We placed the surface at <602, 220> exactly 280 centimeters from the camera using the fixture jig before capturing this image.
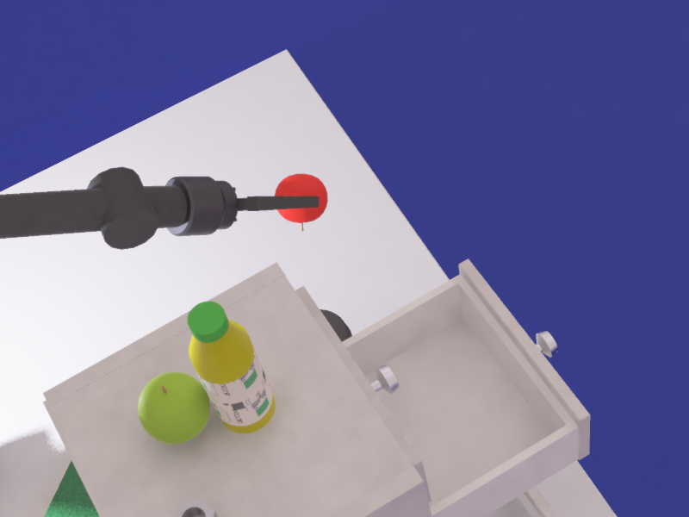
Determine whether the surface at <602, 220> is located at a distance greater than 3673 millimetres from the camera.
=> no
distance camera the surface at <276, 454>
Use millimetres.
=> about 1063 millimetres
